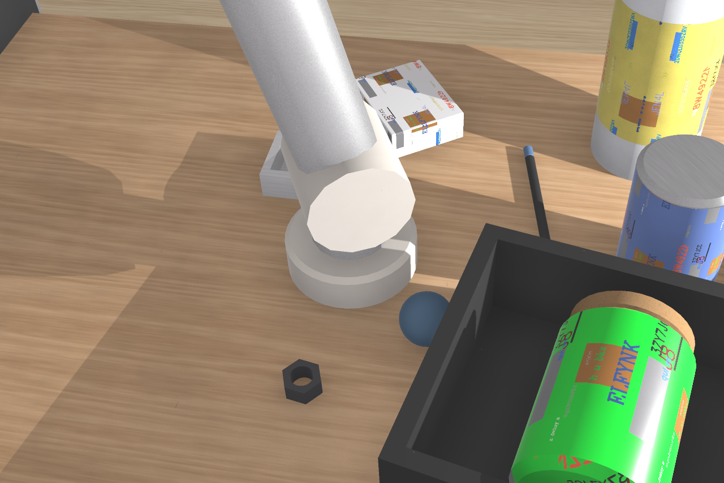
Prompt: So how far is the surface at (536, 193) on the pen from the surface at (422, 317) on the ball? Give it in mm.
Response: 182 millimeters

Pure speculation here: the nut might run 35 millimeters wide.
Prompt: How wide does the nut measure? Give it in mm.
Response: 25 millimeters

